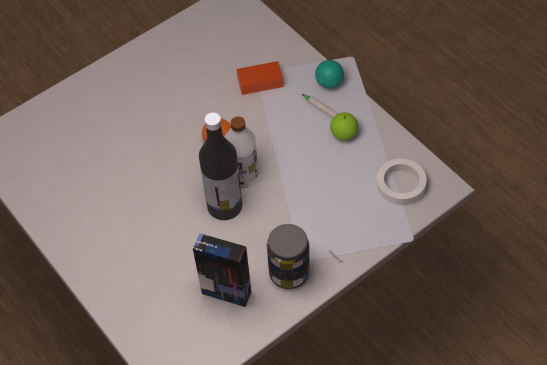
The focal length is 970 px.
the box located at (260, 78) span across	0.06m
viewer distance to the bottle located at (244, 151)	2m
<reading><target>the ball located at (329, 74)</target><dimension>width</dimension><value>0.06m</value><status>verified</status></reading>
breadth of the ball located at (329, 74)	0.06m
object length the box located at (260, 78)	0.1m
